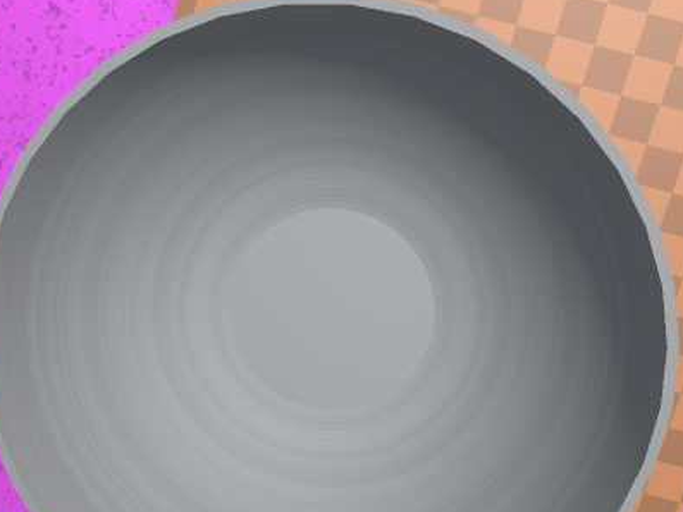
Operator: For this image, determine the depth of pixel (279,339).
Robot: about 238 mm
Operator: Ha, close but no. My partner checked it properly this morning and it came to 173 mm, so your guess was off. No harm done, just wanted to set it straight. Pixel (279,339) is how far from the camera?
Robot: 173 mm
